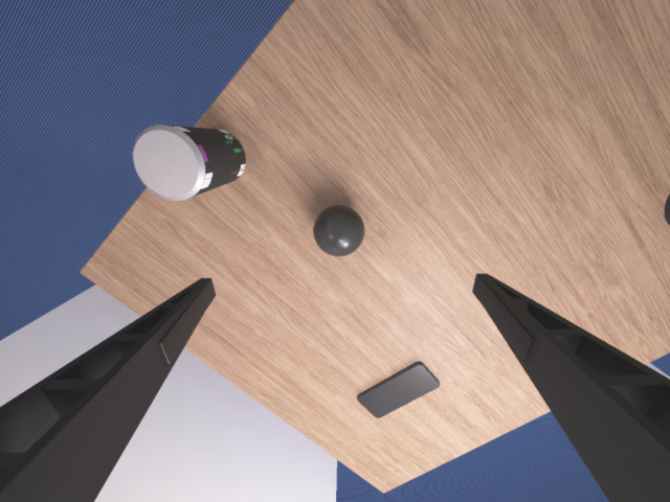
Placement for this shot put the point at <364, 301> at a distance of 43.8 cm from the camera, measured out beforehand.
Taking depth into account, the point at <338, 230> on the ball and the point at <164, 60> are 115.2 cm apart.
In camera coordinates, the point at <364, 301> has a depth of 43.8 cm.
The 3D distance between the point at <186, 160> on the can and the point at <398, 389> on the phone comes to 47.7 cm.
